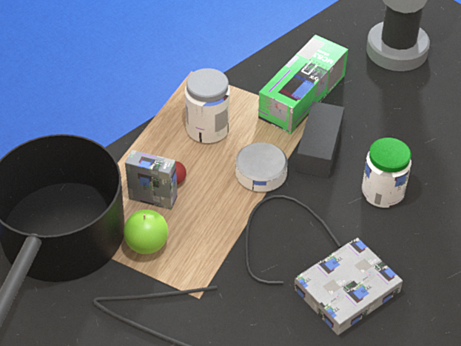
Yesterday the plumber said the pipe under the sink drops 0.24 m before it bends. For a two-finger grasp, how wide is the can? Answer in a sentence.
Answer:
The can measures 0.08 m across.
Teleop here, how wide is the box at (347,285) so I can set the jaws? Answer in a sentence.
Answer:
Measured across, the box at (347,285) comes to 0.13 m.
